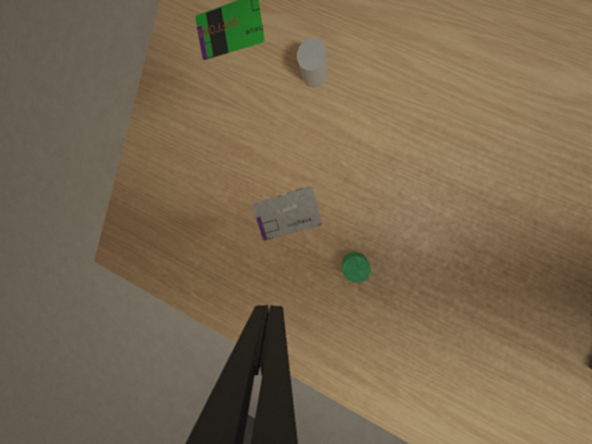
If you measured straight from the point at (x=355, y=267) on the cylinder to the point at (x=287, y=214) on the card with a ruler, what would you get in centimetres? 11 centimetres
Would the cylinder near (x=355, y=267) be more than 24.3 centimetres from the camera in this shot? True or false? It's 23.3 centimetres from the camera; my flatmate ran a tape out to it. false
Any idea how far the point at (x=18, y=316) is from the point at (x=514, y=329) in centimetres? 267.9 centimetres
